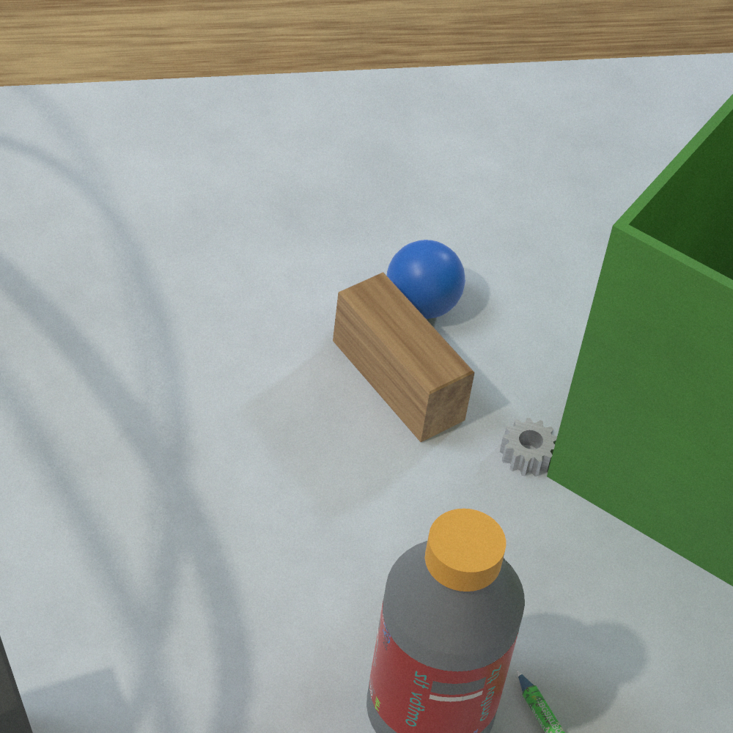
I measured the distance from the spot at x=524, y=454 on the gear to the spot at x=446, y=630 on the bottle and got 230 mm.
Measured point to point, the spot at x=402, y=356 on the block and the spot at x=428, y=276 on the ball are 73 mm apart.
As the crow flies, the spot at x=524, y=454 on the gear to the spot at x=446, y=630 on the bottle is 230 mm.
